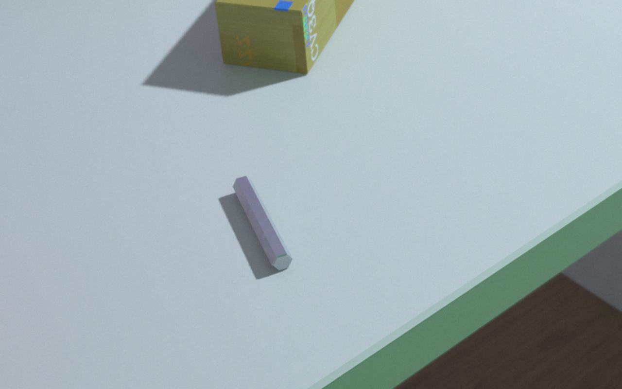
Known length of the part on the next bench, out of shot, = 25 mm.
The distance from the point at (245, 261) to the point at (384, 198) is 68 mm.
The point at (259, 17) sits 522 mm from the camera.
